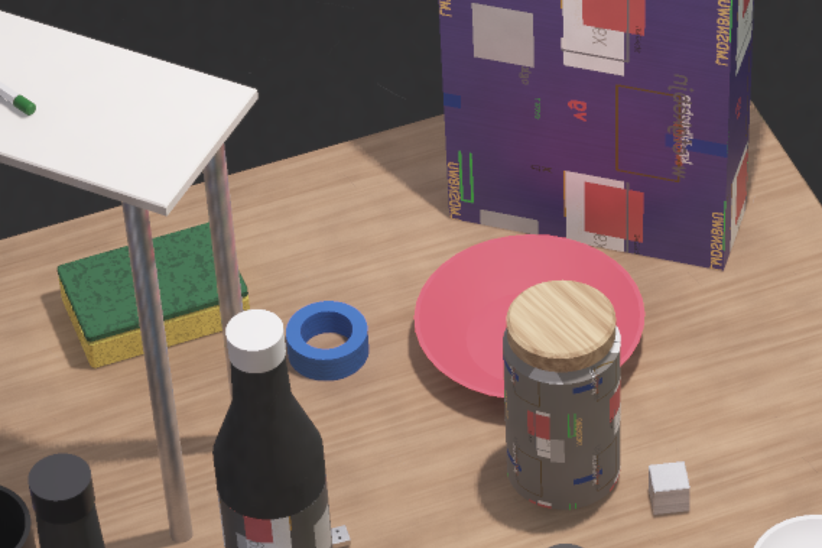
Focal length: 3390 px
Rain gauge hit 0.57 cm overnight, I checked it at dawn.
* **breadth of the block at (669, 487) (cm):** 2
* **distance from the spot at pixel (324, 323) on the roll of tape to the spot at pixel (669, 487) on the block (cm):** 25
